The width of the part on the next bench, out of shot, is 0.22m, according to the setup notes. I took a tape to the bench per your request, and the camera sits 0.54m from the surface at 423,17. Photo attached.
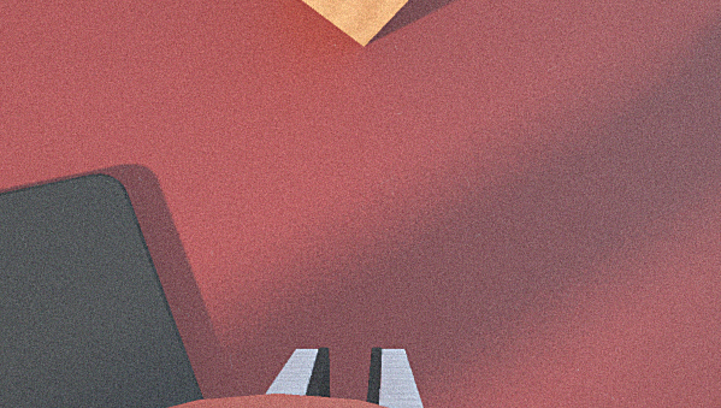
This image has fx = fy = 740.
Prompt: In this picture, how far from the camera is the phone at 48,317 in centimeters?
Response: about 33.6 centimetres

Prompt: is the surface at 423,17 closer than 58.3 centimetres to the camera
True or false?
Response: true

